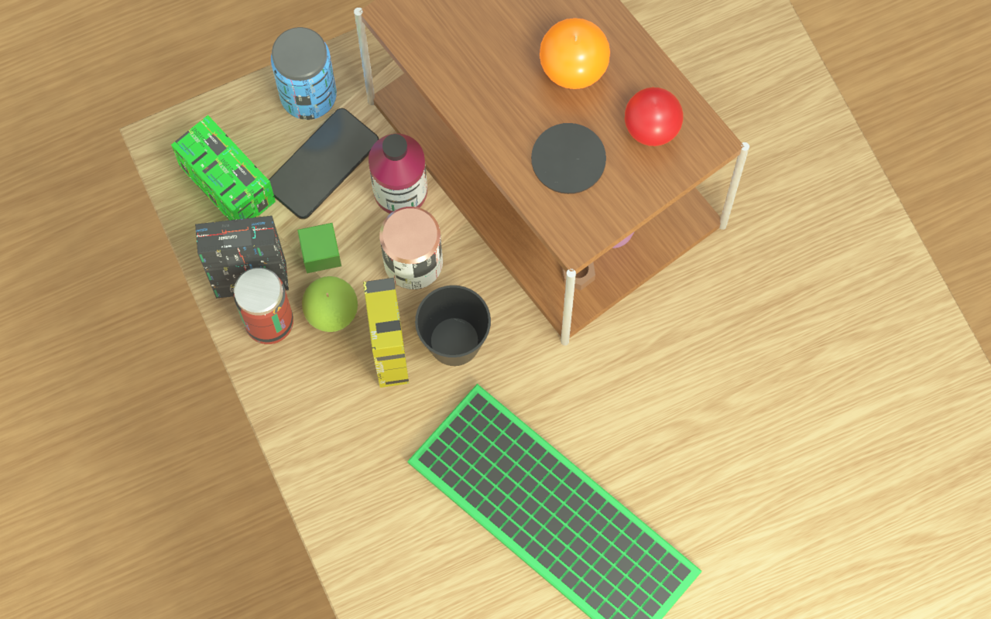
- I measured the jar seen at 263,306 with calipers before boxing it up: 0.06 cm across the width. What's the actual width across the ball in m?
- Looks like 0.07 m.
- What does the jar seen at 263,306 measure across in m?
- Roughly 0.06 m. The 0.06 cm figure must have the wrong number or unit.
